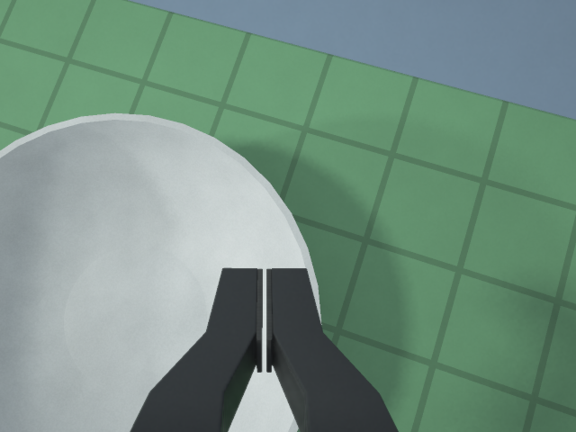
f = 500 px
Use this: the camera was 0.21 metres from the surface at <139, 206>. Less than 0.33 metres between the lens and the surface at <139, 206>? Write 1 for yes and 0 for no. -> 1
